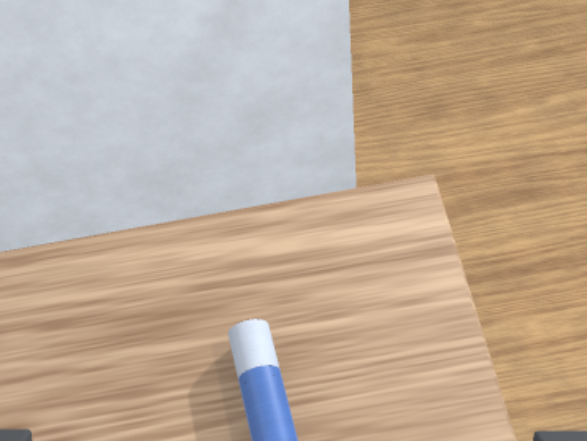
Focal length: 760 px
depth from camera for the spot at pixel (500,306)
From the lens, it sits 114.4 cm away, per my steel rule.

114.4 cm

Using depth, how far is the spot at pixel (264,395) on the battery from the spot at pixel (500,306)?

85.4 cm

